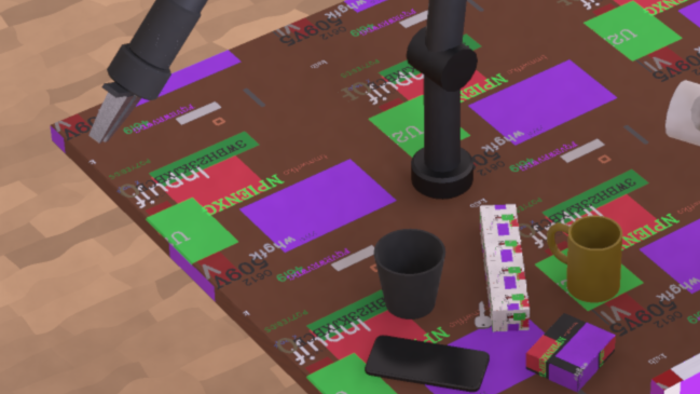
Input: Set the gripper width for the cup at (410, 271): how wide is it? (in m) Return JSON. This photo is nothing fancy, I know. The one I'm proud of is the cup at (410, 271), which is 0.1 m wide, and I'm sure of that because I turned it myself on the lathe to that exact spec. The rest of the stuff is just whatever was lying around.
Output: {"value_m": 0.1}
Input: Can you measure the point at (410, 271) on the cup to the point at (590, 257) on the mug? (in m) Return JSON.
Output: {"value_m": 0.31}
